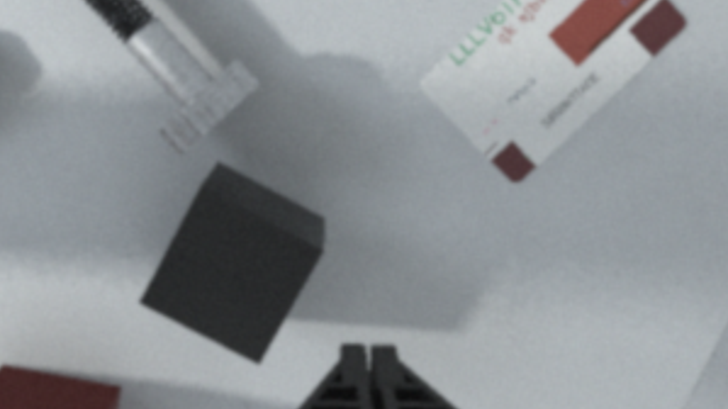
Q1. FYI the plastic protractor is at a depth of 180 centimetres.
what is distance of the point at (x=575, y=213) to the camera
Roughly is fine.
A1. Roughly 34 centimetres

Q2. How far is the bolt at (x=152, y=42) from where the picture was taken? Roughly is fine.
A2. Roughly 29 centimetres

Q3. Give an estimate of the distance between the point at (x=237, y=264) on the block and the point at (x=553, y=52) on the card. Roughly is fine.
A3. Roughly 14 centimetres

